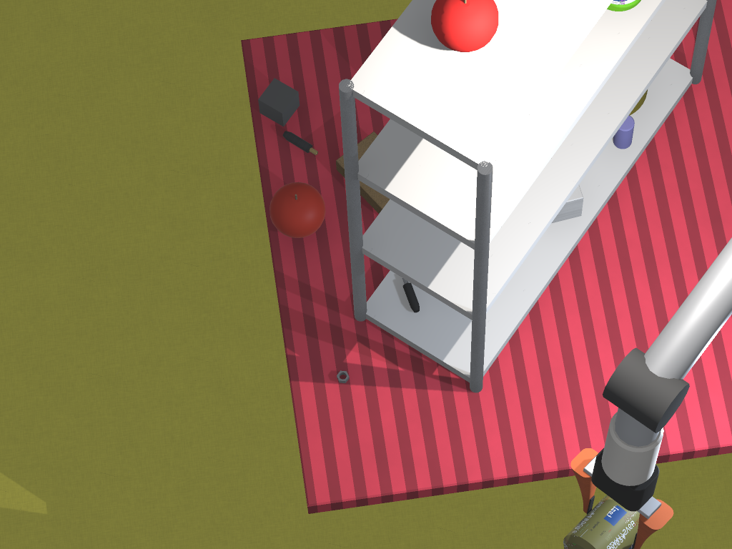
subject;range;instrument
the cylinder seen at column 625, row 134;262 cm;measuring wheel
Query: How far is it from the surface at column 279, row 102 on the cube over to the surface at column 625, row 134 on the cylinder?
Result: It comes to 35 cm.
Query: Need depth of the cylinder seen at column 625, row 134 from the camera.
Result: I'll go with the given 262 cm.
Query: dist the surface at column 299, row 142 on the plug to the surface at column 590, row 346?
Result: 36 cm
